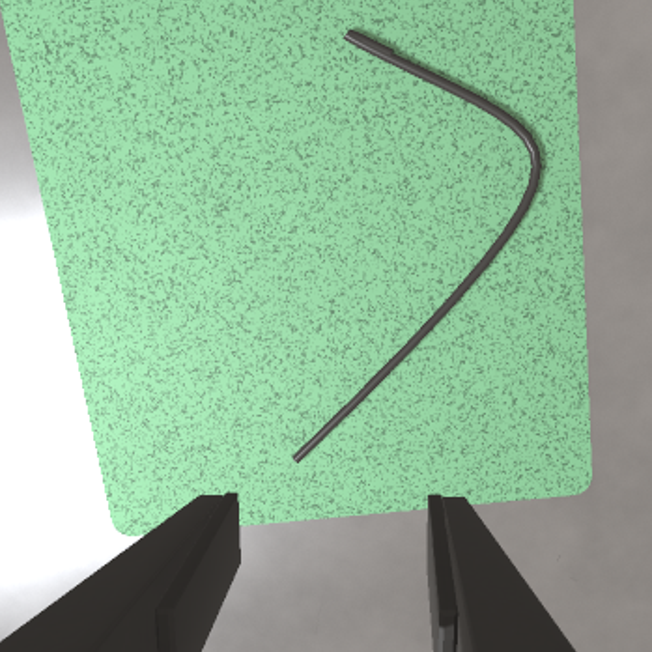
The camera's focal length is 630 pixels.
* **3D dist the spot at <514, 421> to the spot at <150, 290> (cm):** 23.4
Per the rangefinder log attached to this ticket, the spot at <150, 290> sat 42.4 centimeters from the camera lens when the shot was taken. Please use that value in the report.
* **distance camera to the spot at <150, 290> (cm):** 42.4
